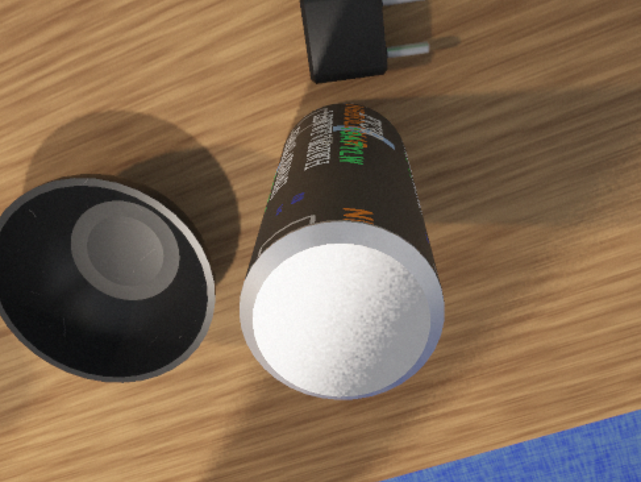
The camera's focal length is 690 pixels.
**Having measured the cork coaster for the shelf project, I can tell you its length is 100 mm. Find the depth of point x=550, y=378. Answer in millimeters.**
Roughly 337 mm.

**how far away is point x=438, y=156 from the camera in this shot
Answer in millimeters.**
Roughly 294 mm.

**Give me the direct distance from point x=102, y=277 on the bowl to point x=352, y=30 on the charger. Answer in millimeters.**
Roughly 158 mm.

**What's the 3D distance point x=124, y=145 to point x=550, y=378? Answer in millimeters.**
Roughly 228 mm.

